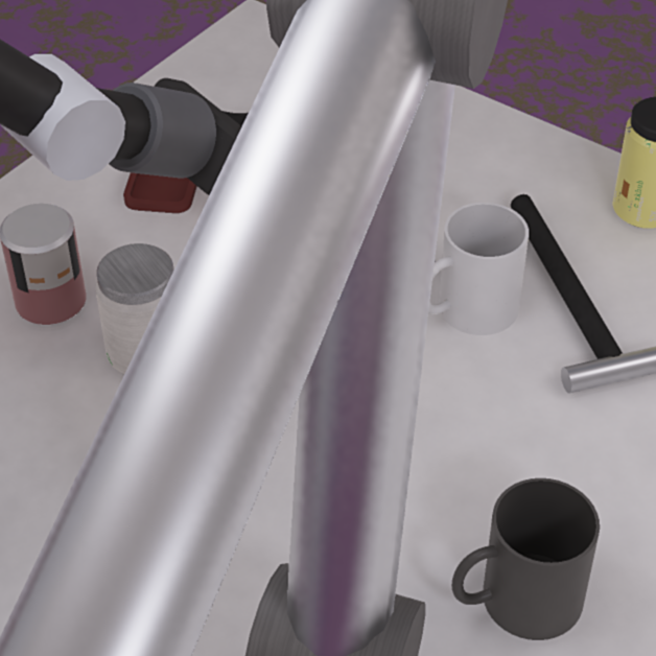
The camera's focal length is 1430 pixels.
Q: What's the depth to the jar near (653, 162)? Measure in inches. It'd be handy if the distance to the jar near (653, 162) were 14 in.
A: Estimated at 59.6 in.
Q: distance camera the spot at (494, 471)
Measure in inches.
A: 53.3 in.
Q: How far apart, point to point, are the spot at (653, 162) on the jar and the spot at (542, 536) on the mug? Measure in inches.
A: Straight line: 18.3 in.
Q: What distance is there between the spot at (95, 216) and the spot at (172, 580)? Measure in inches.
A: Approximately 42.4 in.
